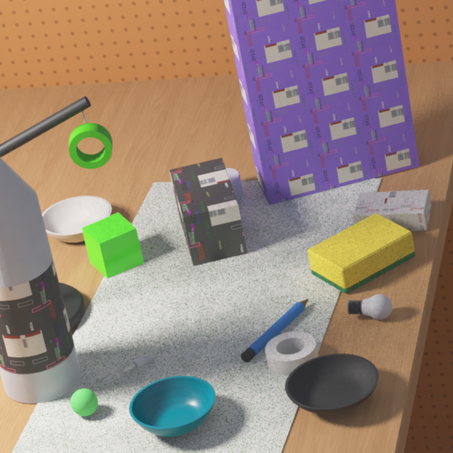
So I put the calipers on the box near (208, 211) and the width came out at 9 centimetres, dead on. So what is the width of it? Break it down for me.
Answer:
Physical size ≈ 9.0 cm (as stated)
Answer: 9.0 cm
